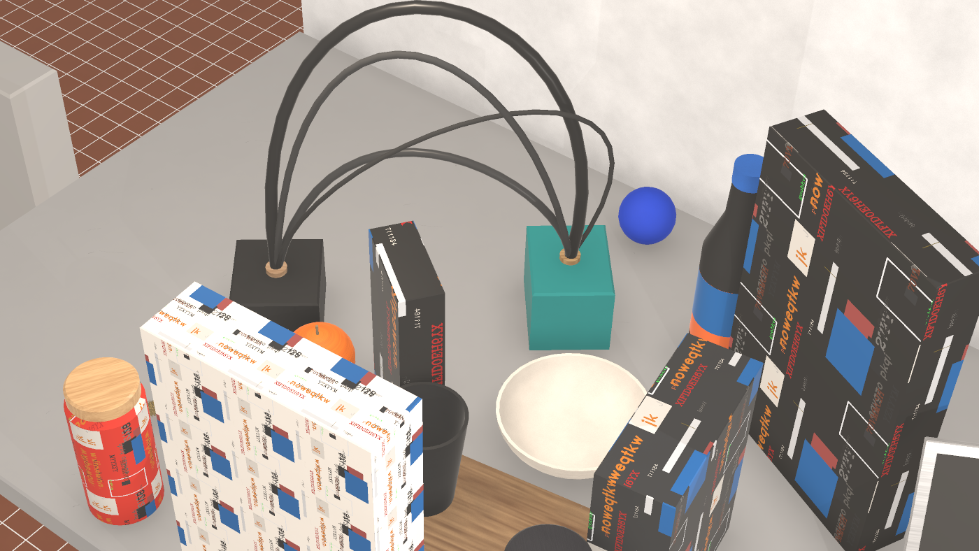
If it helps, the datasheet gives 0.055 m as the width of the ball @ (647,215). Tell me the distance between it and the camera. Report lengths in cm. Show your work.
Physical size = 5.5 cm (from the question)
Edges: (618, 215), (675, 215)
Size in pixels = 675 - 618 = 57 px
Focal length: about 1530 px
Depth = focal length * physical size / size in pixels = 1530 * 5.5 / 57 = 147.6 cm
